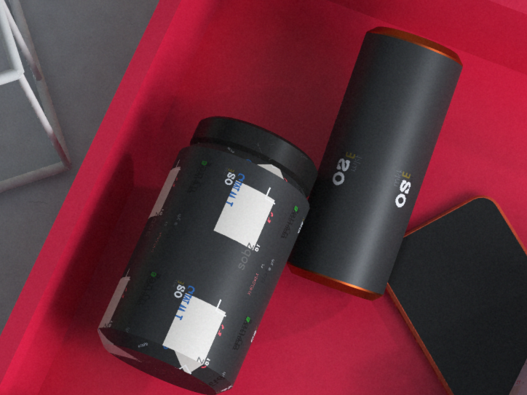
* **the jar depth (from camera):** 28.4 inches
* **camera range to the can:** 29.9 inches
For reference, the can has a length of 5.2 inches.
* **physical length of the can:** 5.2 inches
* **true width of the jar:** 2.7 inches
